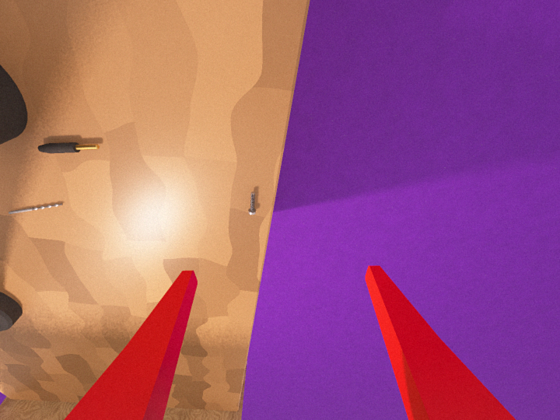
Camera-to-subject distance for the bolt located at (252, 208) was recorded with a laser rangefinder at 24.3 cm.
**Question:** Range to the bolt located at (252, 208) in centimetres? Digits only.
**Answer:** 24.3

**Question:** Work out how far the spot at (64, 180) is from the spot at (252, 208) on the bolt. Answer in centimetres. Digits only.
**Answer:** 17.2

